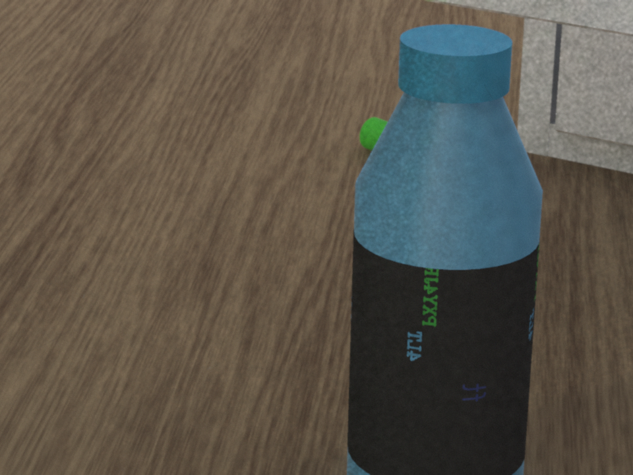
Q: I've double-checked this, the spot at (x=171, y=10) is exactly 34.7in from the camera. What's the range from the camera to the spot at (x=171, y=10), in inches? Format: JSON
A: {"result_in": 34.7}
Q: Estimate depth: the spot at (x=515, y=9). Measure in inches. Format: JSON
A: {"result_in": 19.6}
